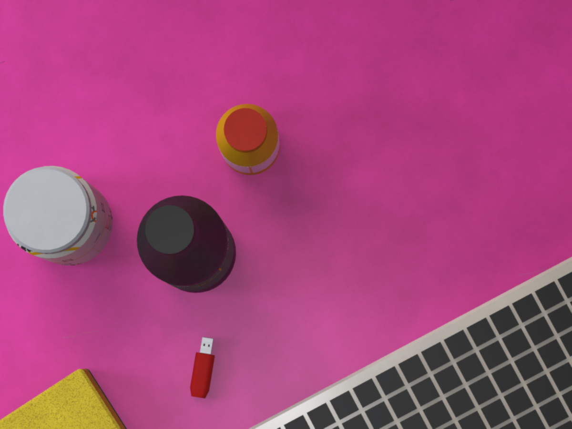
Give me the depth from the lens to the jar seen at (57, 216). 1.175 meters
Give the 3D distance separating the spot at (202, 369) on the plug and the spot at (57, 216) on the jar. 0.176 meters
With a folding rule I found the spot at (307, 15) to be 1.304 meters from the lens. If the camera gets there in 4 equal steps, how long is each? 0.326 meters
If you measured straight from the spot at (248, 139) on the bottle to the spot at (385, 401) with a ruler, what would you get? 0.222 meters
